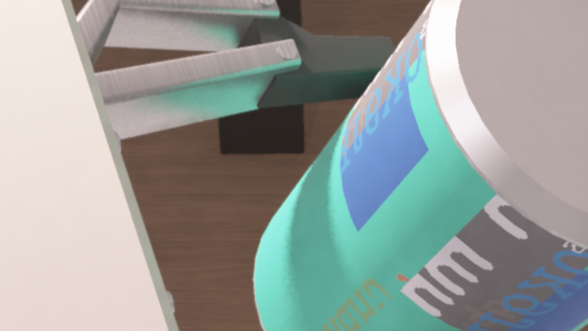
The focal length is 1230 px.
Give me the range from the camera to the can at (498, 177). Roughly 227mm from the viewpoint.
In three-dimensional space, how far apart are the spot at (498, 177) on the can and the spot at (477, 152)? 6mm
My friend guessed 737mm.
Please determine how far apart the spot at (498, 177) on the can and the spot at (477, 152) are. Straight line: 6mm.
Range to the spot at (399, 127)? It's about 246mm away.
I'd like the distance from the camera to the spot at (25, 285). 208mm from the camera.
